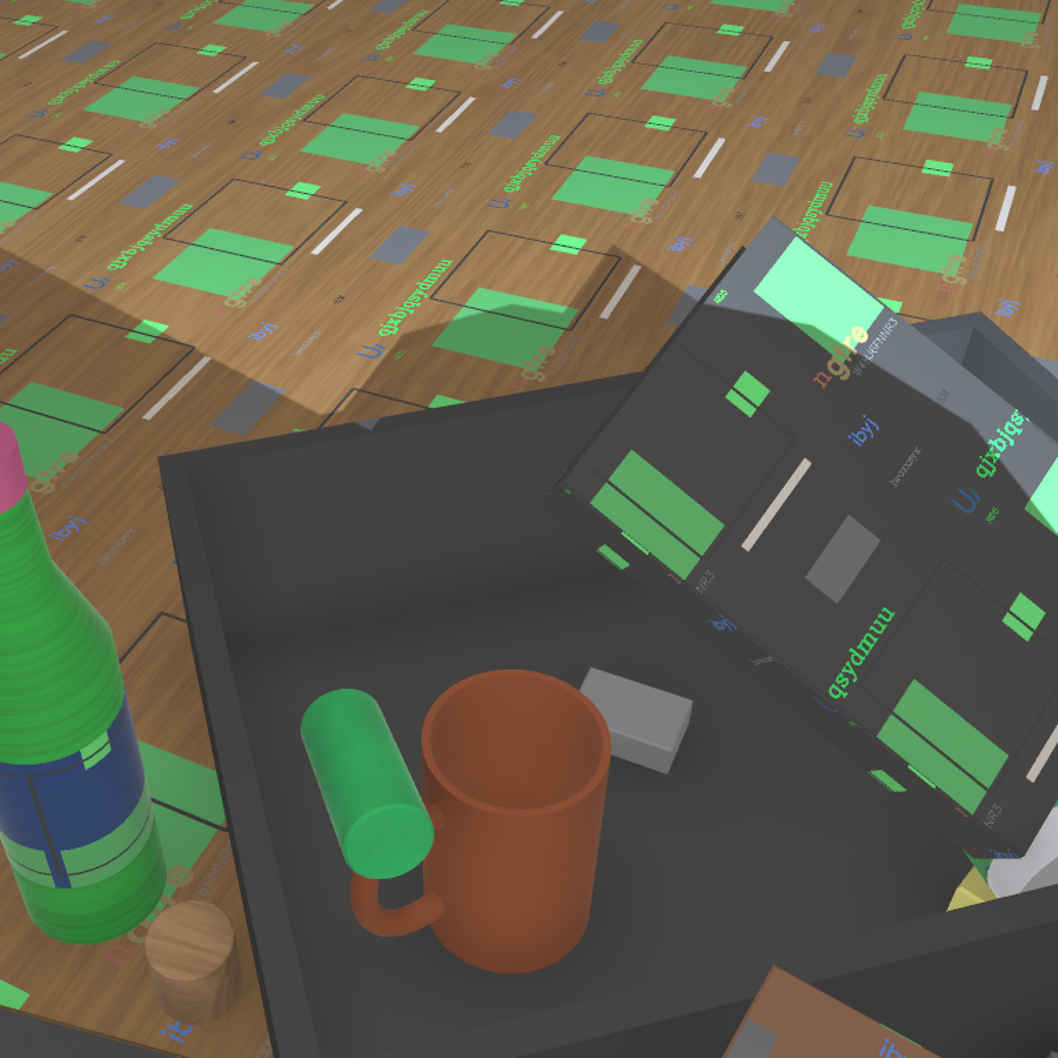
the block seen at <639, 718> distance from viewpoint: 58.5 centimeters
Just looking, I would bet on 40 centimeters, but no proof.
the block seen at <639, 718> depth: 58.5 centimeters
